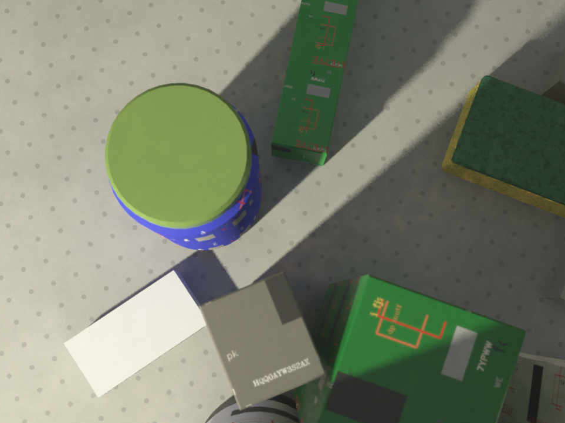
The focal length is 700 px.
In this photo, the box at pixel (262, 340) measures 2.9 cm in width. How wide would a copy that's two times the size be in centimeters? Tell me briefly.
It works out to 5.8 cm.
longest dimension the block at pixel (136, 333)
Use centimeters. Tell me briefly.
6.8 cm end to end.
